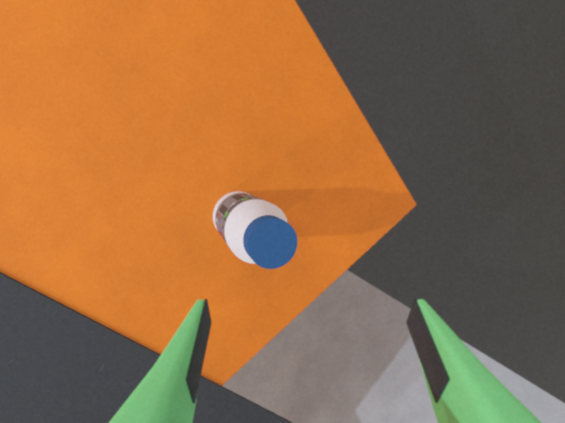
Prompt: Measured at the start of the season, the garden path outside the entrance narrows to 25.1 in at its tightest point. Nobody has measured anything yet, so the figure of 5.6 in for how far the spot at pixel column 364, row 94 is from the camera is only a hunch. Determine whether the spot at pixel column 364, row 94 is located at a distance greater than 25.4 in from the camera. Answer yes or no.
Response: Yes

